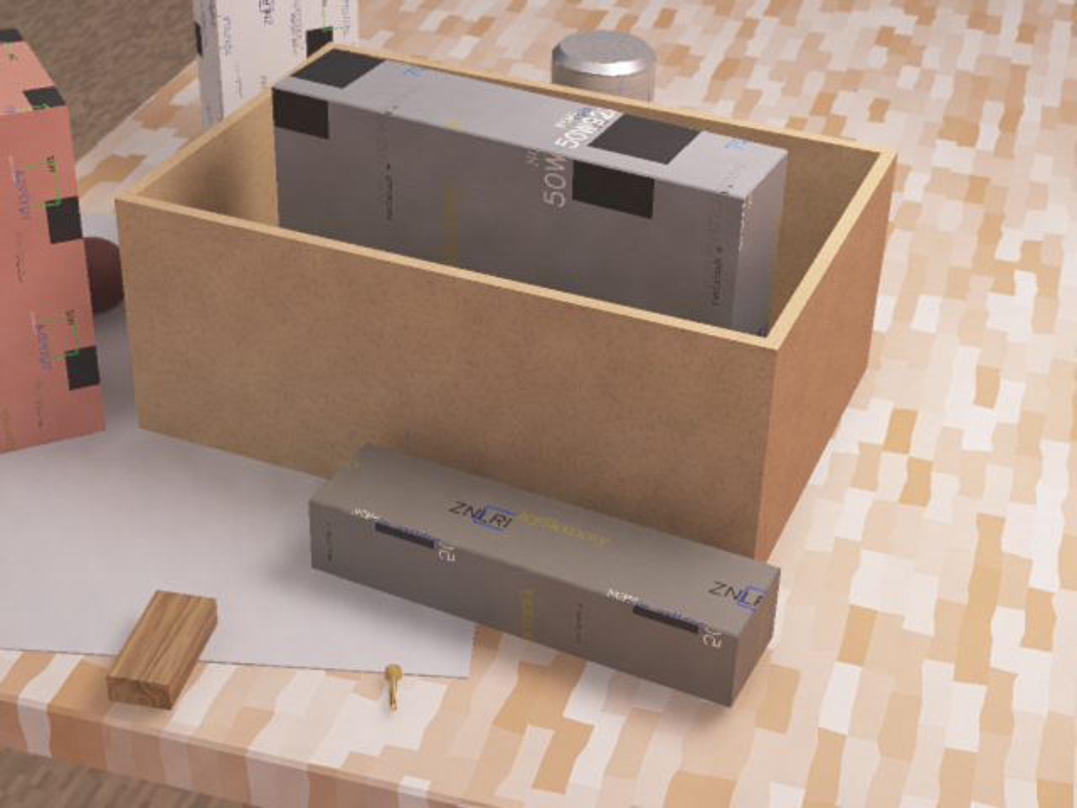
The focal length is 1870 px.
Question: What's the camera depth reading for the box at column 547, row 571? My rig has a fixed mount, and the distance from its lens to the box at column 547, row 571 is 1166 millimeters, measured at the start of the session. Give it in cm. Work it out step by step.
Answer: Distance from the camera ≈ 116.6 cm (as stated)
No estimate is needed, so the answer is 116.6 cm.
